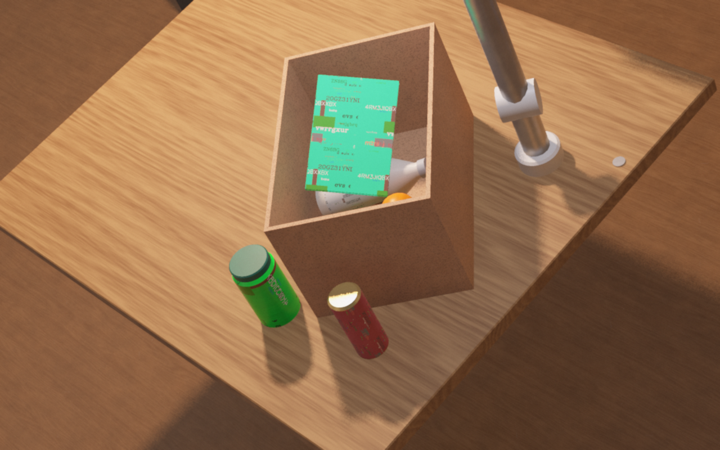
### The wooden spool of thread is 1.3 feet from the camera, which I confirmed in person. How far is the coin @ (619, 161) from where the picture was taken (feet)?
7.7

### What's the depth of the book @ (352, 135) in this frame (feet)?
7.6

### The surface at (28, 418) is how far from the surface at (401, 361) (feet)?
5.1

